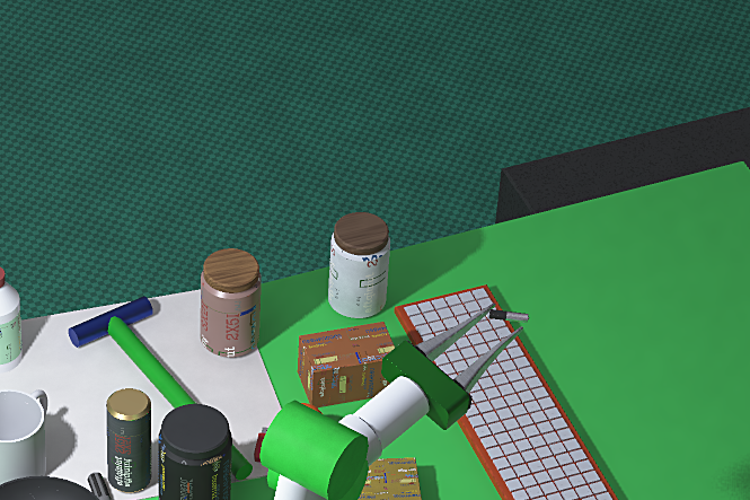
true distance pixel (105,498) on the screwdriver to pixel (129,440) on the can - 9 cm.
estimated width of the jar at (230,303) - 7 cm.
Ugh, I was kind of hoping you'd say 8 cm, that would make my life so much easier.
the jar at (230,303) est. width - 7 cm.
